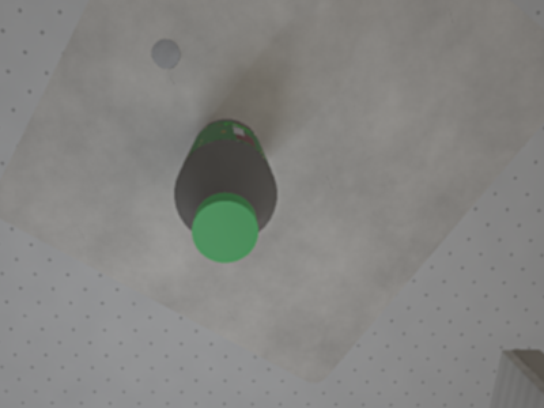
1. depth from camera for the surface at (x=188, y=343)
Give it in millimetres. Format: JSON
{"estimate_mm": 417}
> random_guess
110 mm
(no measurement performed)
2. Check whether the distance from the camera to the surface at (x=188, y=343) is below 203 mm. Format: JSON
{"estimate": false}
